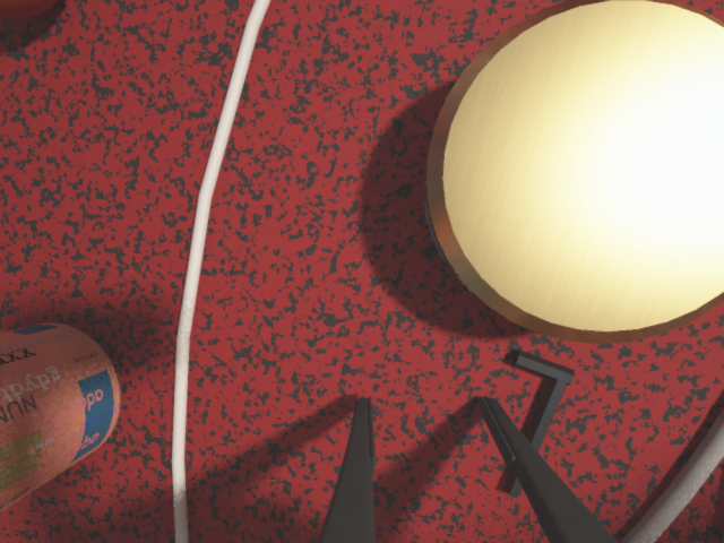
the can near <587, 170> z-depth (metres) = 0.097
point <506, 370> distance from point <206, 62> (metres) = 0.148
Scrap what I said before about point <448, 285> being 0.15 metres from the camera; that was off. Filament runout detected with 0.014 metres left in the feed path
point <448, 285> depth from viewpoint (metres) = 0.137
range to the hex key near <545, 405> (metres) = 0.131
